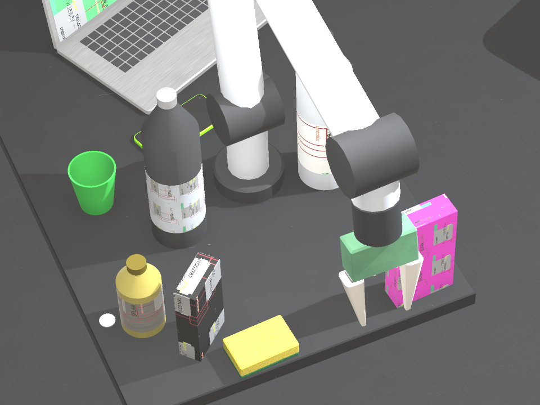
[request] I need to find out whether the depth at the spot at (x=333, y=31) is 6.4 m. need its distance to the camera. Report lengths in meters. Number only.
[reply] 4.72
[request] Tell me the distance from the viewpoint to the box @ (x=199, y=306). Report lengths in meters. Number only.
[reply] 2.95
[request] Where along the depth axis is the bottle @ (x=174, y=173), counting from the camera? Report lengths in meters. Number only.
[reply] 3.04
